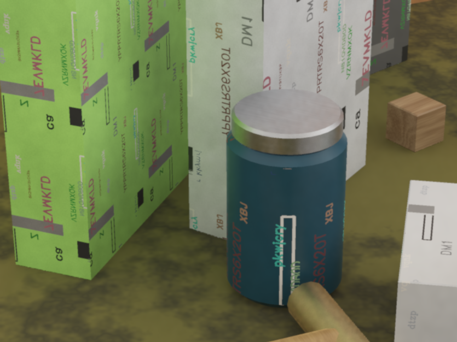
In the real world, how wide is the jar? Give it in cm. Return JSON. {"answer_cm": 7.5}
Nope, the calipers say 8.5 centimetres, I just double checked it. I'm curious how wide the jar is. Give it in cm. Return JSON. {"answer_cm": 8.5}
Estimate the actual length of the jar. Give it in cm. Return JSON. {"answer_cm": 16}
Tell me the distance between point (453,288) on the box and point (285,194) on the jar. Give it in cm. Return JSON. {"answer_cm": 14.7}
